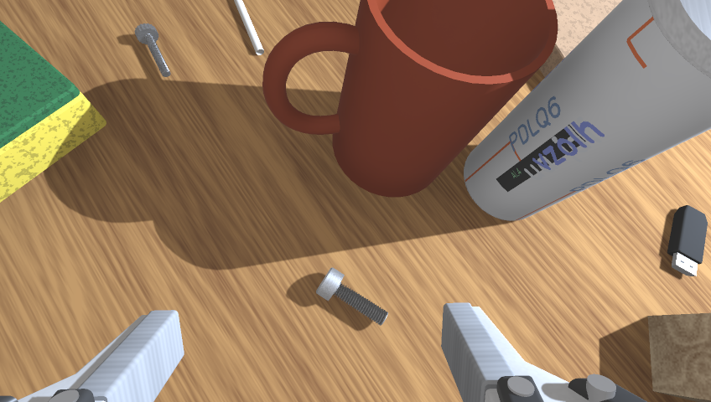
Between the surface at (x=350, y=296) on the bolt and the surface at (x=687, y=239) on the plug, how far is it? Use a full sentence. As the crow flies, the surface at (x=687, y=239) on the plug to the surface at (x=350, y=296) on the bolt is 217 millimeters.
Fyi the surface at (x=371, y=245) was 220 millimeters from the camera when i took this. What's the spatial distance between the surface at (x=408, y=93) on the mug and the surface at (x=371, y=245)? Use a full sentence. In the real scene, the surface at (x=408, y=93) on the mug and the surface at (x=371, y=245) are separated by 106 millimeters, point to point.
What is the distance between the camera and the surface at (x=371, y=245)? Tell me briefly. The surface at (x=371, y=245) sits 220 millimeters from the camera.
